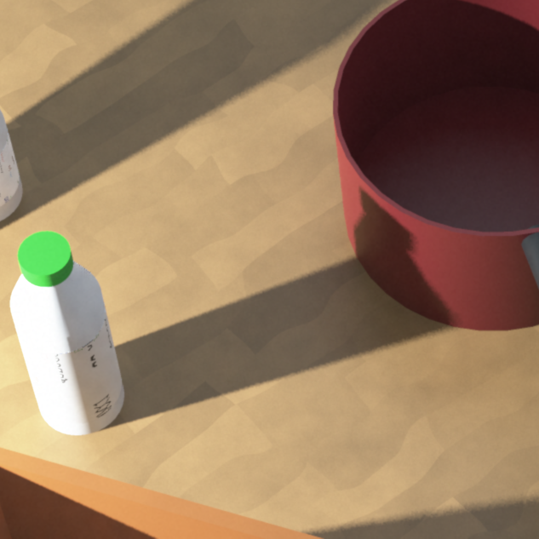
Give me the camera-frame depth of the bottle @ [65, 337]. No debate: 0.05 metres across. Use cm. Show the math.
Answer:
Real size = 5.0 cm (from the question)
Edges: (20, 343), (108, 321)
Size in the image = sqrt((108 - 20)**2 + (343 - 321)**2) = 91 px
Focal length ~ 2400 px
Depth = focal length * real size / size in the image = 2400 * 5.0 / 91 = 131.9 cm
